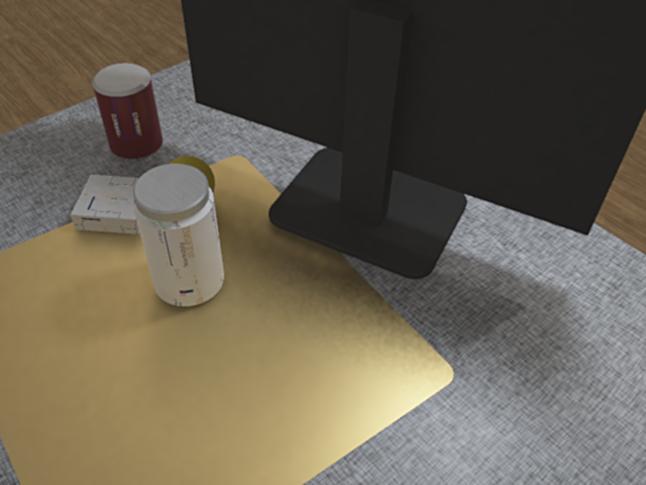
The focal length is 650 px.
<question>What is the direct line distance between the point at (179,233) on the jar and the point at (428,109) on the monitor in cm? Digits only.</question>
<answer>29</answer>
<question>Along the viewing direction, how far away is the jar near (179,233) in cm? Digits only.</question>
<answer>63.3</answer>
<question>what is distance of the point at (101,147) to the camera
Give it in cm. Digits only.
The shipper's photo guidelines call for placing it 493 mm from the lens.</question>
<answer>91.2</answer>
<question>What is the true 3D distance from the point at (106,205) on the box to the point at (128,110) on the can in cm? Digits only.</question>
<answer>13.2</answer>
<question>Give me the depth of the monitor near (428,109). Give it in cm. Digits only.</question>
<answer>68.6</answer>
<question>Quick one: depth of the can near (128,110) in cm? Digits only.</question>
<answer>83.3</answer>
